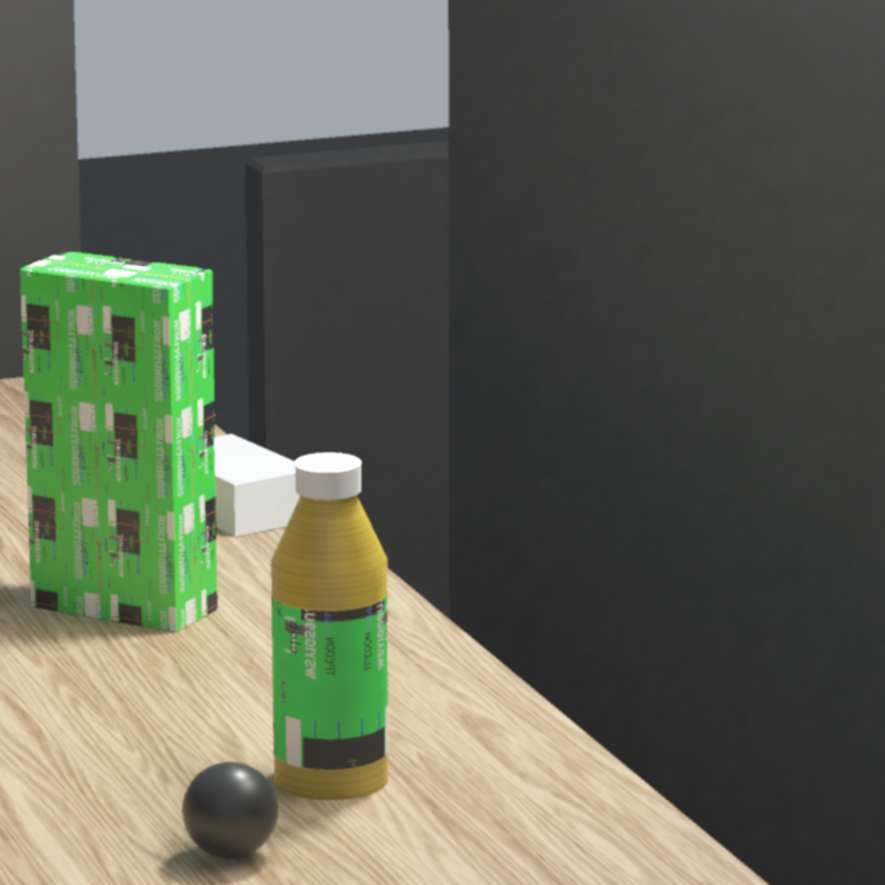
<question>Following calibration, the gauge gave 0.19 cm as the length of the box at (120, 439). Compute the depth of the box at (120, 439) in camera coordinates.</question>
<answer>Approximately 2.21 metres.</answer>
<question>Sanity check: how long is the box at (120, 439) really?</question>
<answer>0.19 cm can't be right. It looks like about 0.19 metres.</answer>
